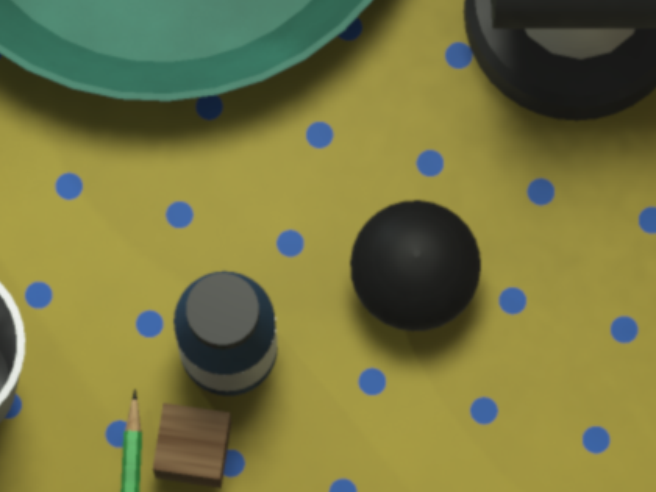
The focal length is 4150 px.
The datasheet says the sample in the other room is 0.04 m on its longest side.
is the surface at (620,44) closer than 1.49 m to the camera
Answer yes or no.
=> No.
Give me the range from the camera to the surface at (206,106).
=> 1.83 m.
